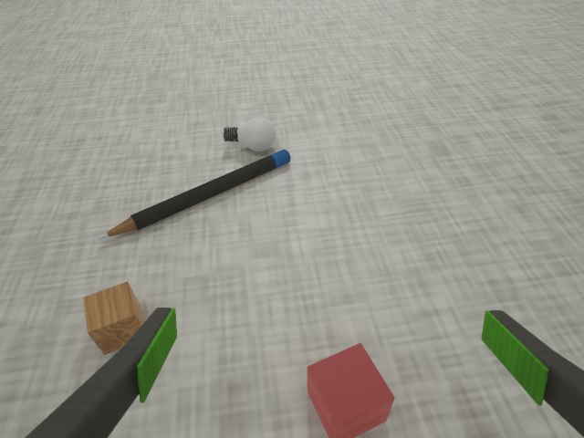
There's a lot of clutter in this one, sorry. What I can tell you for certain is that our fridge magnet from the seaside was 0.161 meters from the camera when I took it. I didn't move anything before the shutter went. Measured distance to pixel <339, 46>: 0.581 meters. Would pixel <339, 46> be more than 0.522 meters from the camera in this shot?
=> Yes
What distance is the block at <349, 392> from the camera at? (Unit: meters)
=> 0.204 meters from the camera.
